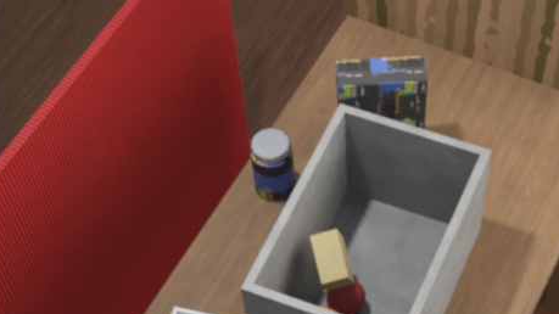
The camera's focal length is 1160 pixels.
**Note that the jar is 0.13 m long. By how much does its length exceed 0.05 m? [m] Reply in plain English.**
Going by the figure you gave, it's 0.08 m.

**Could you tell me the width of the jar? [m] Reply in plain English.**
0.07 m

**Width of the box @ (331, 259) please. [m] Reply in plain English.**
0.05 m wide.

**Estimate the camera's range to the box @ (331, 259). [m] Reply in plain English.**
1.85 m from the camera.

